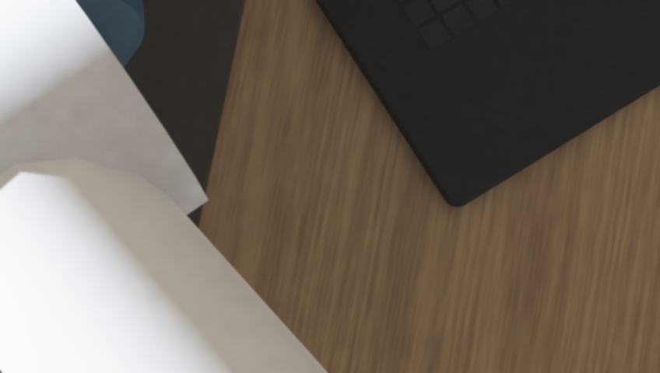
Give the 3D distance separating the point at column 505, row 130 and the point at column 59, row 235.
Approximately 24.3 in.

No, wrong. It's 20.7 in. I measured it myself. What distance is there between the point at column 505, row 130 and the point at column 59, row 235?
20.7 in.

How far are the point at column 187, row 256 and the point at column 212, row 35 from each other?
Approximately 36.5 in.

